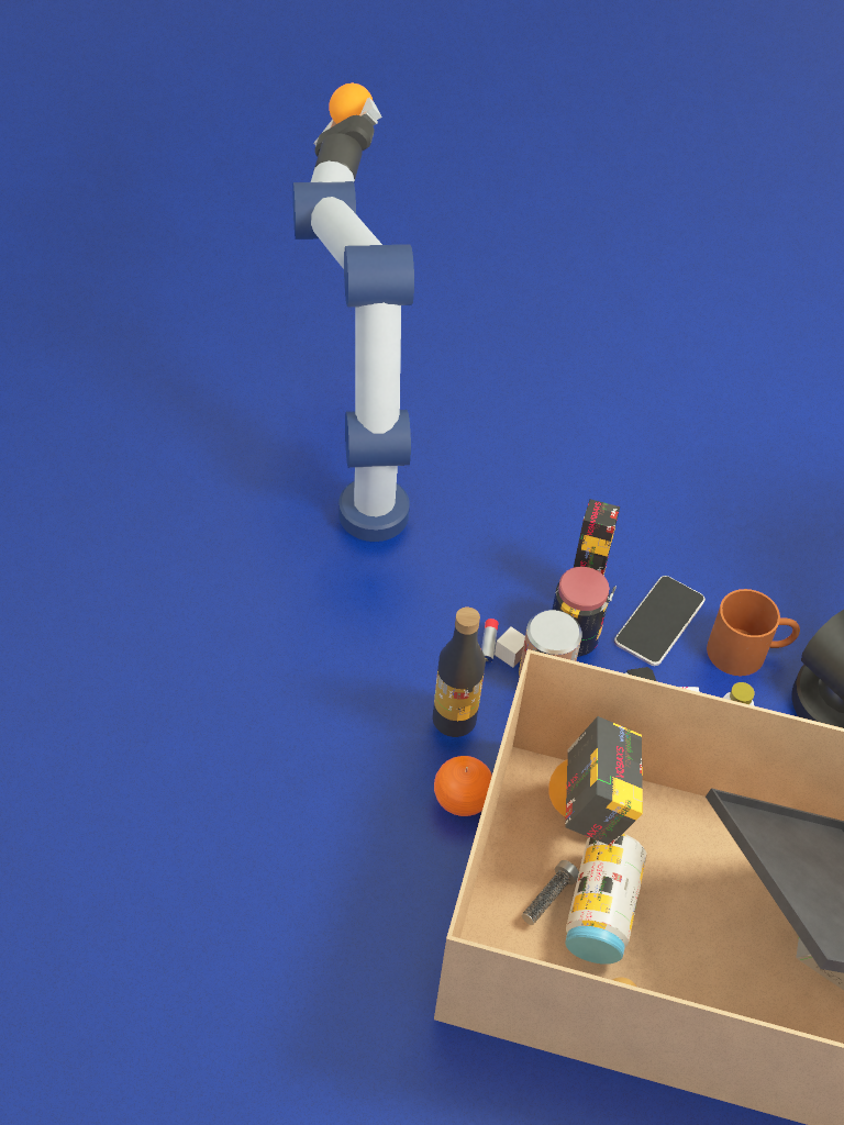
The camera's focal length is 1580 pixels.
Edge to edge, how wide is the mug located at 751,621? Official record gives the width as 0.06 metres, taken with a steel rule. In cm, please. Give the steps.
True size = 6.0 cm (from the question)
So the width is 6.0 cm.
